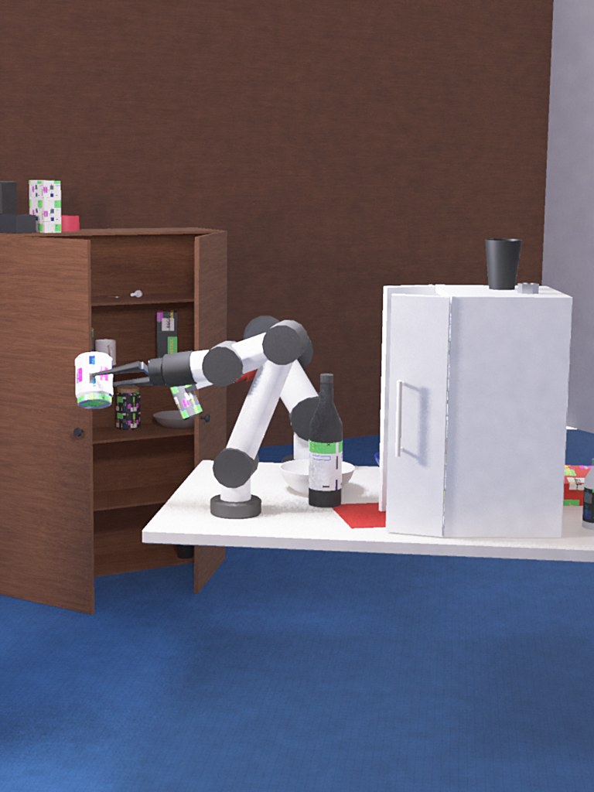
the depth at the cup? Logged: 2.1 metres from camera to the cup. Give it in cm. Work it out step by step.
Depth ≈ 210.0 cm, as given
So the depth is 210.0 cm.
